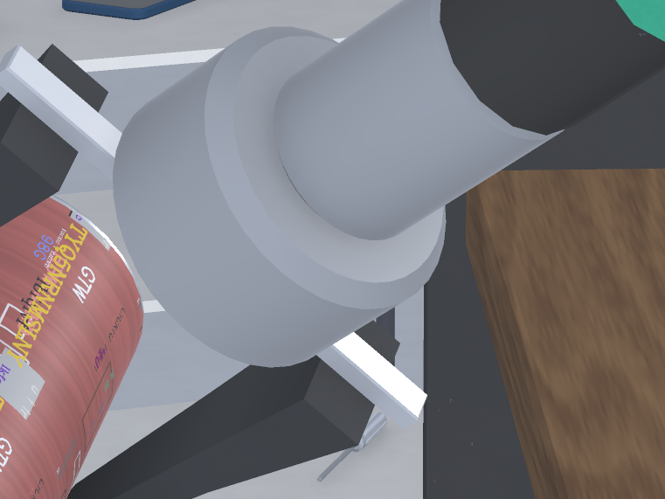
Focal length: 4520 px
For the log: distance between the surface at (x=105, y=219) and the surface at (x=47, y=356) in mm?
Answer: roughly 2247 mm
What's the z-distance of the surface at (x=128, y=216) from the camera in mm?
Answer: roughly 980 mm
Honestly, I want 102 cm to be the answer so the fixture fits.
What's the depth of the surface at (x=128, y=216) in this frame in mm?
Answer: roughly 980 mm
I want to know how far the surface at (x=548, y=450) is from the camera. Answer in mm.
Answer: roughly 1342 mm
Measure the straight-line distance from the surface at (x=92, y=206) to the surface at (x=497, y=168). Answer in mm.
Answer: roughly 2406 mm
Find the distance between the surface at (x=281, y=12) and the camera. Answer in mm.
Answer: roughly 3186 mm
